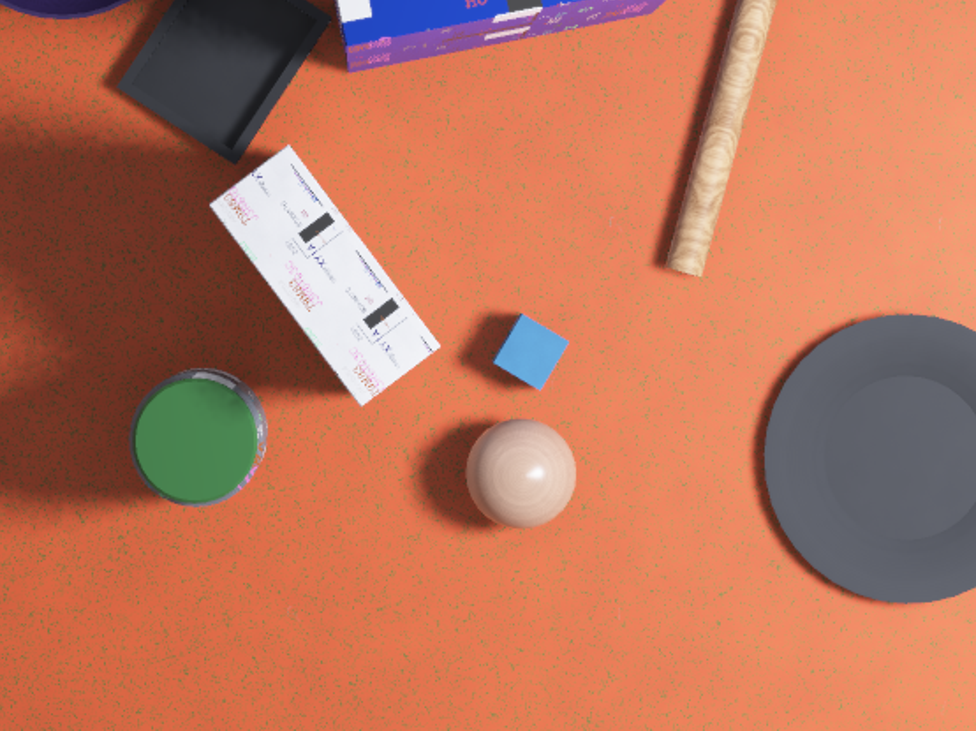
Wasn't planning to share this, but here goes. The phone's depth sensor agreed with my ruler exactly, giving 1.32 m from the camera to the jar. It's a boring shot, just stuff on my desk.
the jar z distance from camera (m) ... 1.32
